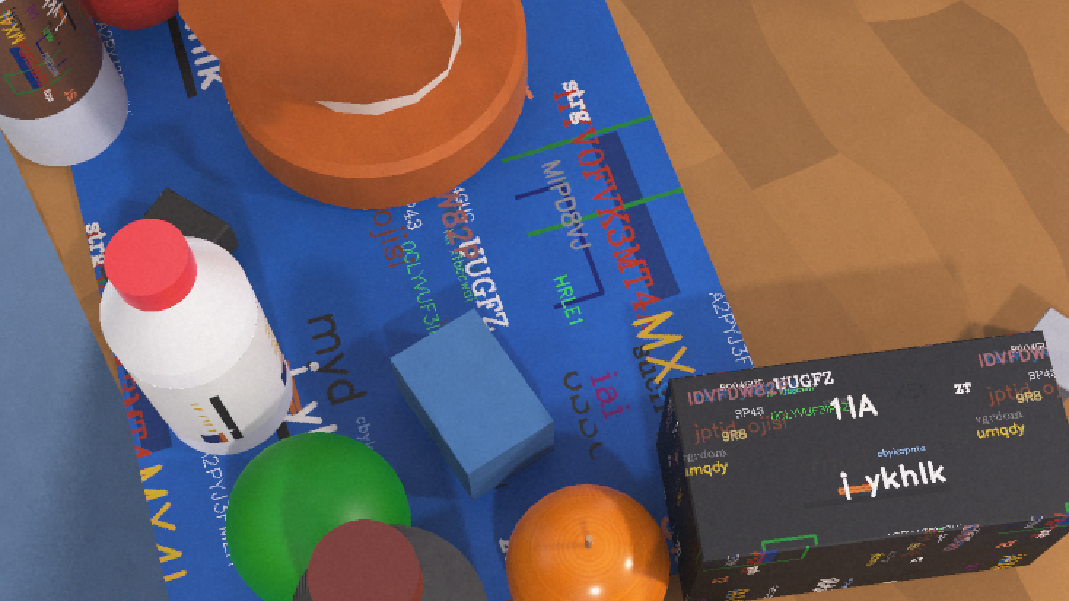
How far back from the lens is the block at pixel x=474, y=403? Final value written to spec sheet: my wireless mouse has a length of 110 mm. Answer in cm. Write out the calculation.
True span ≈ 6.6 cm
Edge pixels: (430, 335), (519, 470)
Apparent span = sqrt((519 - 430)^2 + (470 - 335)^2) = 162 px
Focal length ≈ 1400 px
Depth = focal length * true span / apparent span = 1400 * 6.6 / 162 = 57.0 cm
